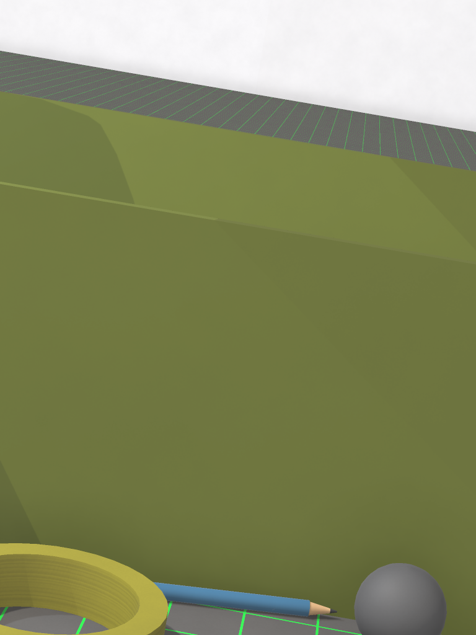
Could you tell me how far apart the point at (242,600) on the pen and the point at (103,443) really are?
9.3 centimetres
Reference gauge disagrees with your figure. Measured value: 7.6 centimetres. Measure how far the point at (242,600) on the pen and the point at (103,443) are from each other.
7.6 centimetres
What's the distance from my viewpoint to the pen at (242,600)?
55.5 centimetres
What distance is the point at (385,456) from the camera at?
55.1 centimetres
